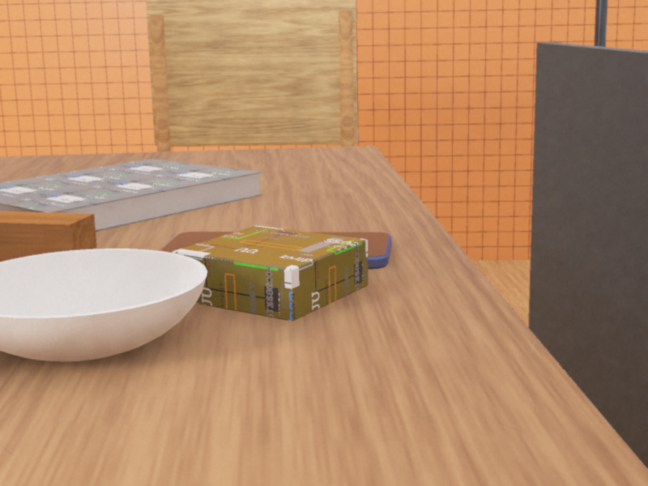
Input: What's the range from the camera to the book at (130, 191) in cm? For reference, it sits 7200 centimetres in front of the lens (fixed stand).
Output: It looks closer to 77.2 centimetres, so I'd double-check that 7200 centimetres.
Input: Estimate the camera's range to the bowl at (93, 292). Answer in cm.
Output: 52 centimetres
